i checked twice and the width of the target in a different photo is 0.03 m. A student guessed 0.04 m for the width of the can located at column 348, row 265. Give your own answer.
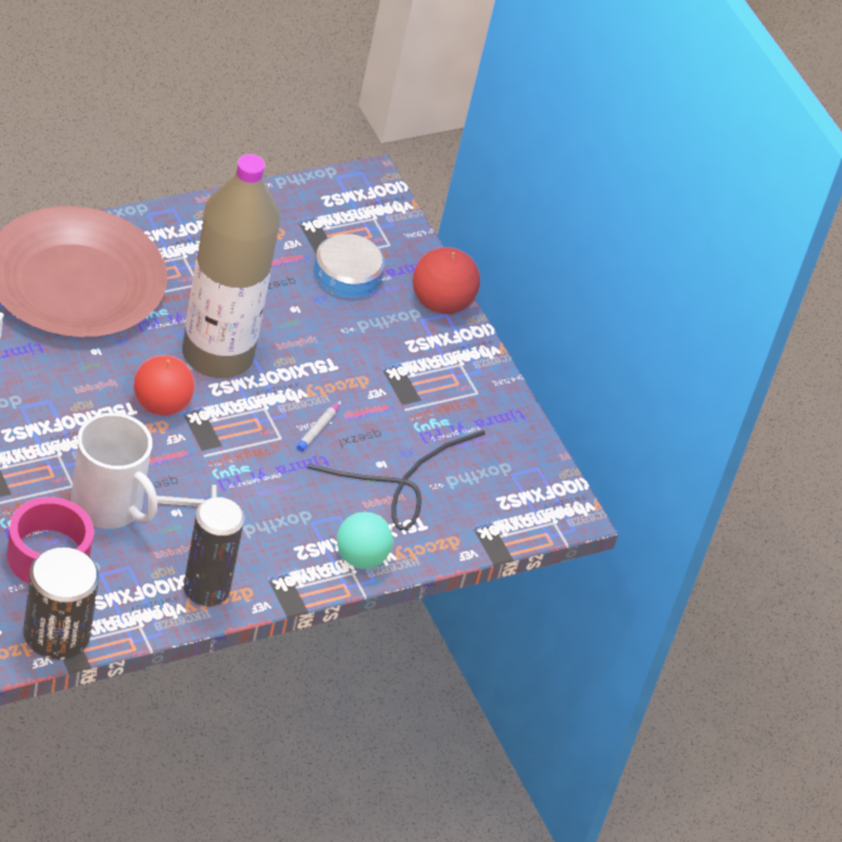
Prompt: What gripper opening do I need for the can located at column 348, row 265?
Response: 0.08 m

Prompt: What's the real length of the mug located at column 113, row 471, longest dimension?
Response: 0.13 m

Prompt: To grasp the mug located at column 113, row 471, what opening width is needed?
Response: 0.08 m

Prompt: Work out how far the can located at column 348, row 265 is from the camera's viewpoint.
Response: 3.7 m

